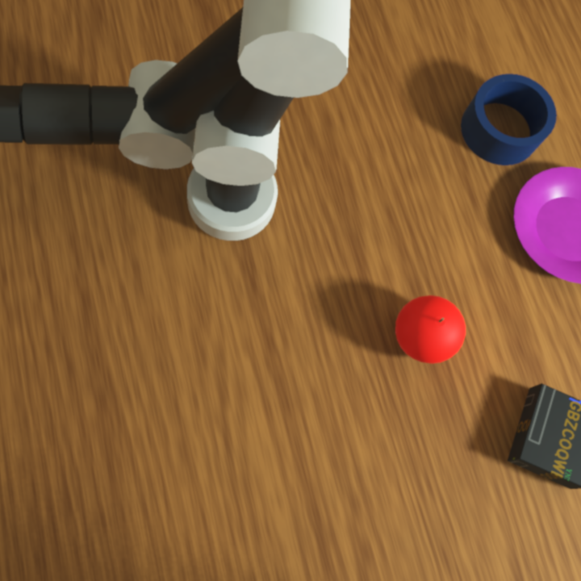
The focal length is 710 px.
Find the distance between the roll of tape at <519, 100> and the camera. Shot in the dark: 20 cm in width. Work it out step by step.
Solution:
True size ≈ 10.9 cm
Endpoints: (475, 154), (539, 83)
Apparent size = √((539 - 475)² + (154 - 83)²) = 96 px
Distance = focal length × true size / apparent size = 710 × 10.9 / 96 = 80.6 cm
